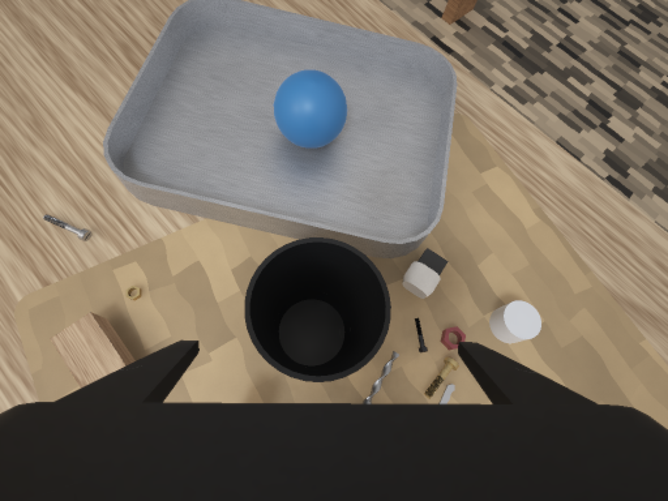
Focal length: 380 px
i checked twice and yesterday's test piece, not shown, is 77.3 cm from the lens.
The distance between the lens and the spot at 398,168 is 35.4 cm.
